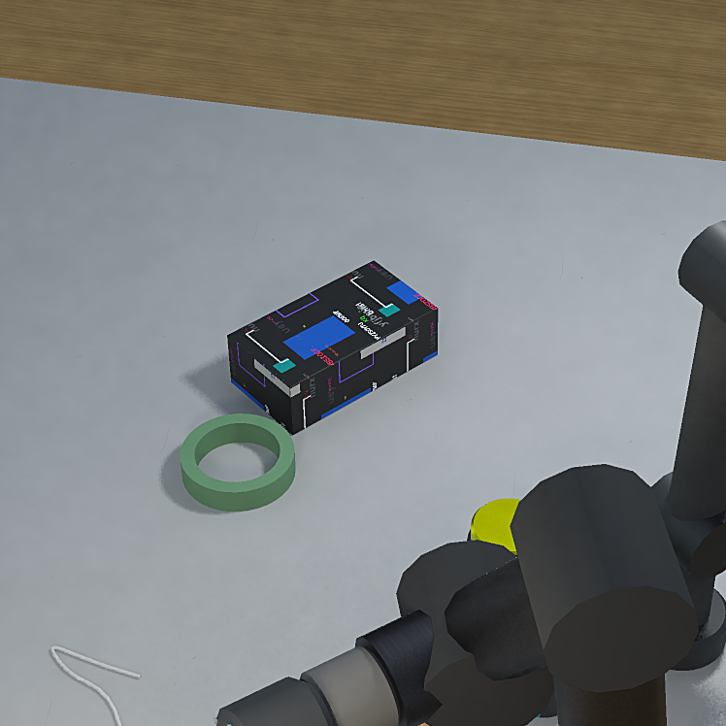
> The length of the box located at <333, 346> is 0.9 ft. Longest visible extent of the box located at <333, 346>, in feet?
0.9 ft
